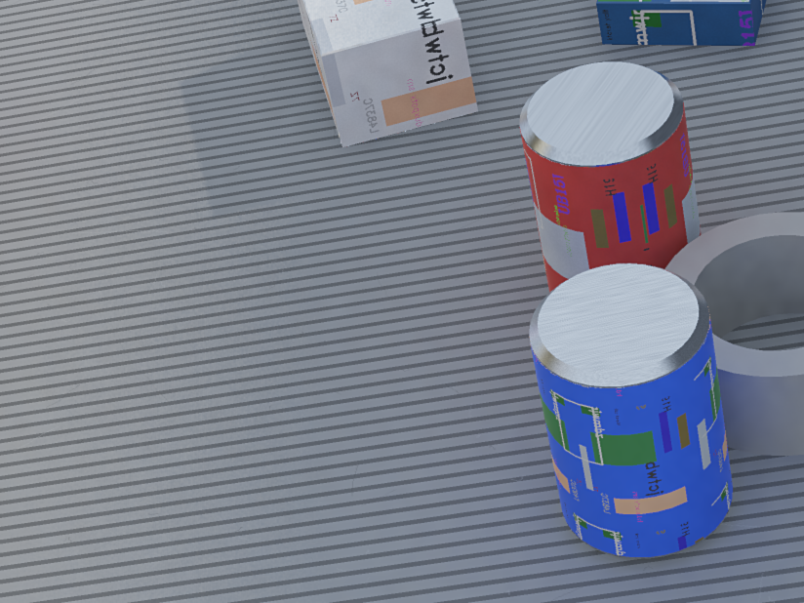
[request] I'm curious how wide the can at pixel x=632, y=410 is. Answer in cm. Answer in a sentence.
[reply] The physical width of the can at pixel x=632, y=410 comes out to 7.2 cm.
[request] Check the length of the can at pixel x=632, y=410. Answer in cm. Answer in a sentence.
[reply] The overall length of the can at pixel x=632, y=410 works out to 12.6 cm.
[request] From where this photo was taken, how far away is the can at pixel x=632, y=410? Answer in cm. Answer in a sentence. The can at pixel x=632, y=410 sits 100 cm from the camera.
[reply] Measured from the camera, the can at pixel x=632, y=410 is 100 cm away.
